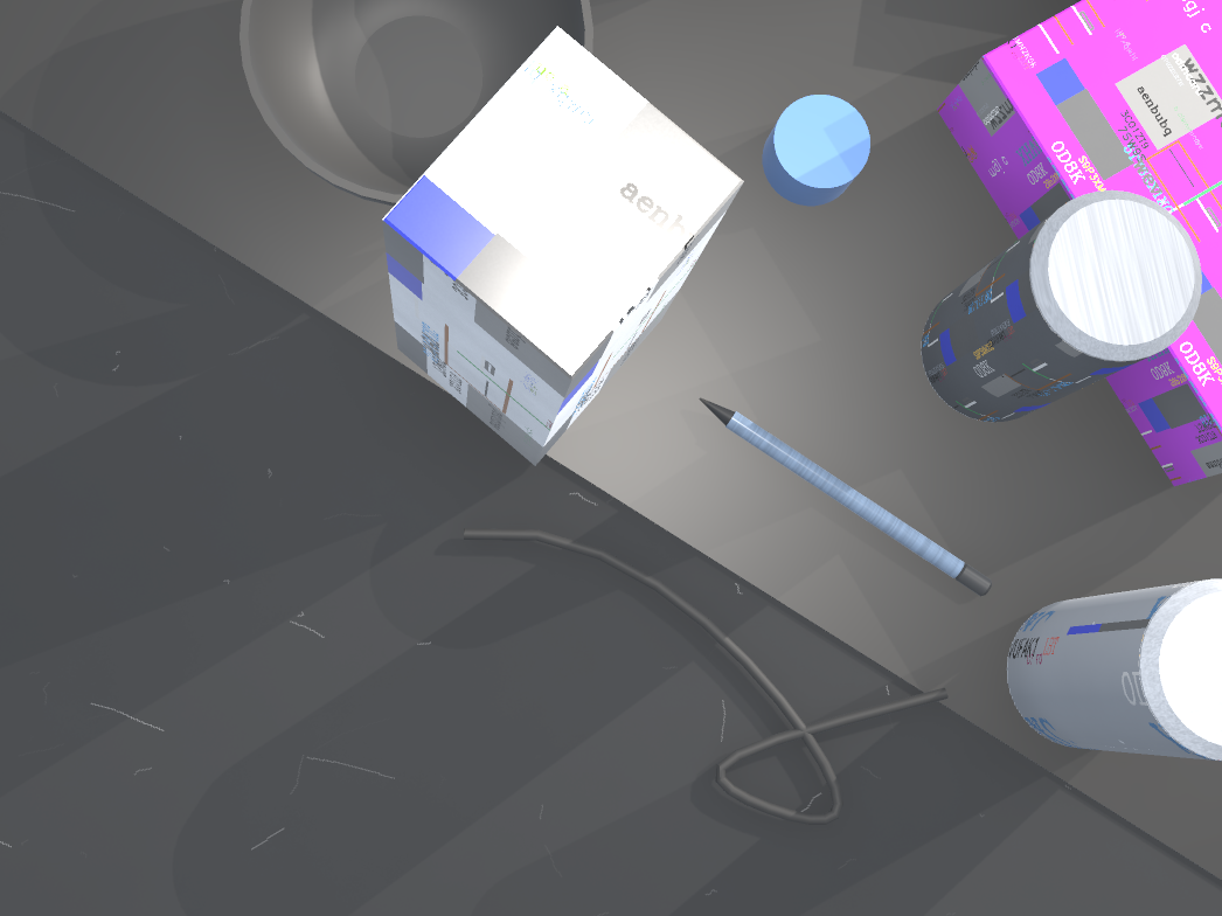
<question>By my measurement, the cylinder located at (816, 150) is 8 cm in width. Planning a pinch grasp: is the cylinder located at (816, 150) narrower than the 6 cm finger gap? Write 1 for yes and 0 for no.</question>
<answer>0</answer>
